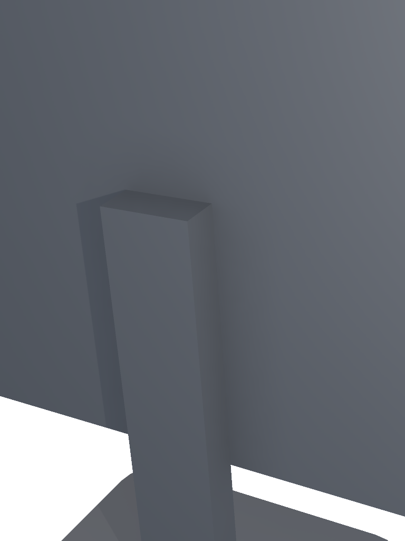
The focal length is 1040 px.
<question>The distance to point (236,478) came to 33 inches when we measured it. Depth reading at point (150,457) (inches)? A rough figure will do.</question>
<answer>about 26 inches</answer>
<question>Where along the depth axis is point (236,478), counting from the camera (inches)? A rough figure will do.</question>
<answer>33 inches</answer>
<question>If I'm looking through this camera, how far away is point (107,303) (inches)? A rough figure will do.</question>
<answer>about 26 inches</answer>
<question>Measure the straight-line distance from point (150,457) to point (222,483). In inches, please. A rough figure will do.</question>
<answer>about 2 inches</answer>
